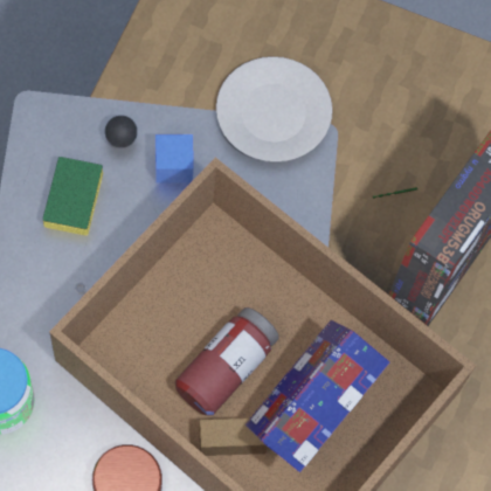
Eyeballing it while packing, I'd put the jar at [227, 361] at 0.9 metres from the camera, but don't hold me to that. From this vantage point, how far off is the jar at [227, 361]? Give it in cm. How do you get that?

Real size ≈ 6.0 cm
Edge pixels: (208, 344), (246, 378)
Size in the image = sqrt((246 - 208)^2 + (378 - 344)^2) = 51 px
Focal length ≈ 1670 px
Depth = focal length * real size / size in the image = 1670 * 6.0 / 51 = 196.5 cm
